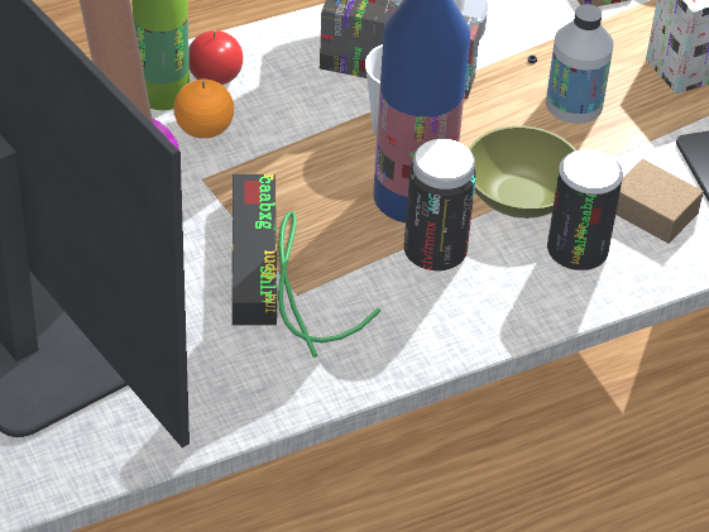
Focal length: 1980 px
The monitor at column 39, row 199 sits 5.9 ft from the camera.
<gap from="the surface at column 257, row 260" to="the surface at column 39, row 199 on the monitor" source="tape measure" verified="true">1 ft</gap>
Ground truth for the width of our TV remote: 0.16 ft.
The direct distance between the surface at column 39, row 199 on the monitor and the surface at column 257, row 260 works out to 1 ft.
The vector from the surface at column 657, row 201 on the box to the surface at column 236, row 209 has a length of 1.4 ft.
